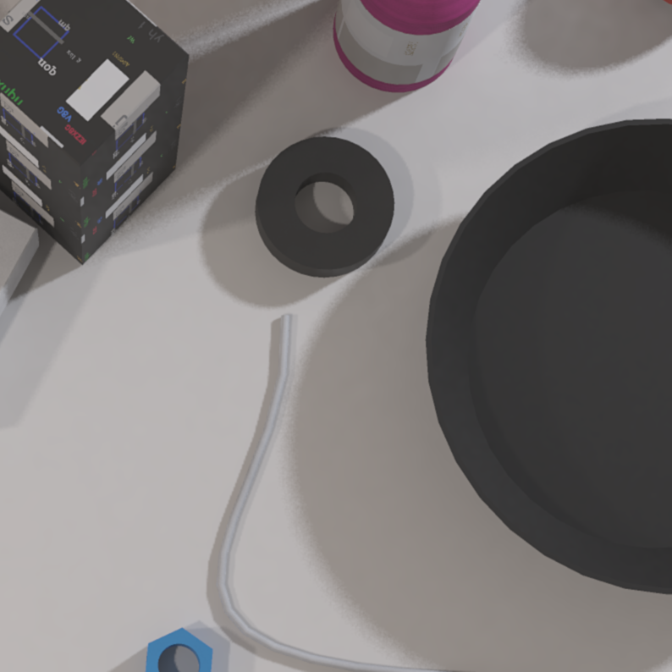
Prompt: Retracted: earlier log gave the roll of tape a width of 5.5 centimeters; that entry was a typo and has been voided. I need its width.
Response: 7 centimeters.

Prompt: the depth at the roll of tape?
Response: 123.1 centimeters.

